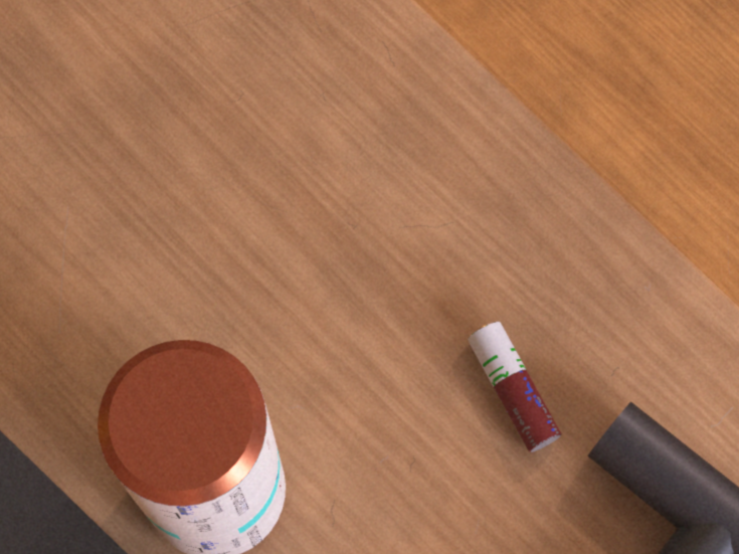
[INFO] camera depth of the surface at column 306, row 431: 707 mm.
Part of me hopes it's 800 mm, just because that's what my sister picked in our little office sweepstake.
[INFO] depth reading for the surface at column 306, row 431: 707 mm.
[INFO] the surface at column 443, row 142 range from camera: 740 mm.
